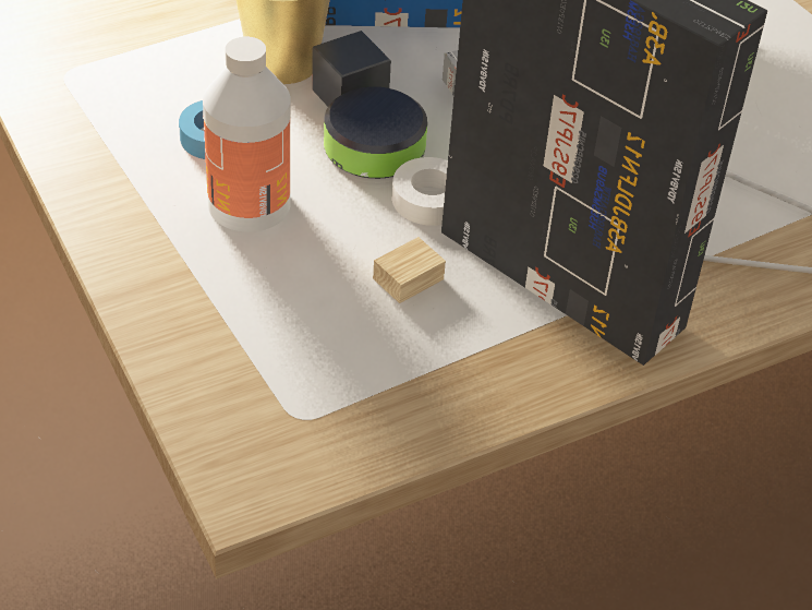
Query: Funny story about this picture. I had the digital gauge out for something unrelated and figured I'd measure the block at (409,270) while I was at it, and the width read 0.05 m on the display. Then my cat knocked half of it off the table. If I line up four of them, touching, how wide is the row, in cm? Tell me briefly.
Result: That comes to 20 centimetres.
